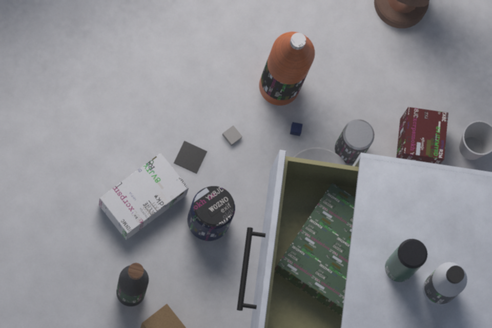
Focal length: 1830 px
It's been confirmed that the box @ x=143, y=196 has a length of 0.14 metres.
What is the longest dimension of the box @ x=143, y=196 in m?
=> 0.14 metres
